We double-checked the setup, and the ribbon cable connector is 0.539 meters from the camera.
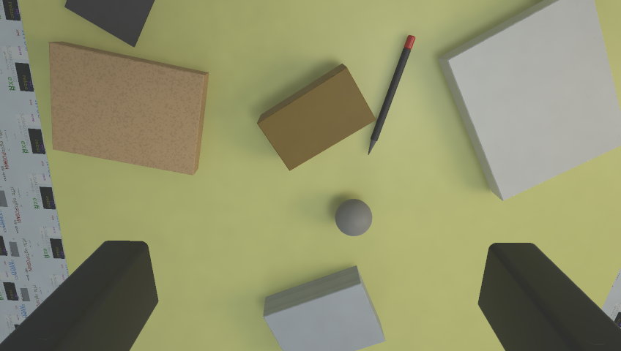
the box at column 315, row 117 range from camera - 0.337 meters
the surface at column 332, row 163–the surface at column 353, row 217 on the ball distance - 0.062 meters
